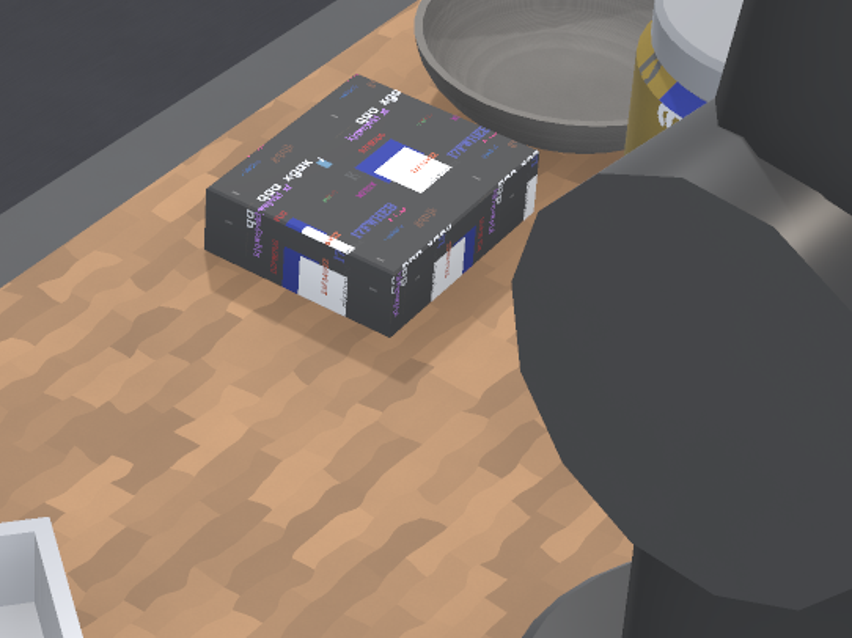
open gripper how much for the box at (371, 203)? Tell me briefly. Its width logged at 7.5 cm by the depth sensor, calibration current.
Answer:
7.5 cm, as you mentioned.
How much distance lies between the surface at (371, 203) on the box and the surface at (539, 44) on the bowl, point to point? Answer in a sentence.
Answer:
I get 13.7 cm.
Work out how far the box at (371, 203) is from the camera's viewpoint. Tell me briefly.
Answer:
95.5 cm.
